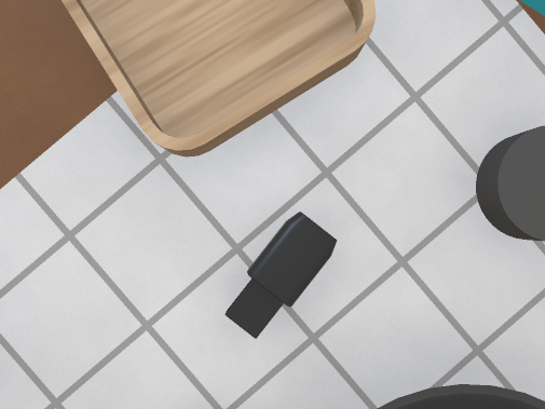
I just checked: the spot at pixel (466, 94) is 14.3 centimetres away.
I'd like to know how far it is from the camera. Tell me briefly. The camera sees the spot at pixel (466, 94) at a depth of 14.3 centimetres.
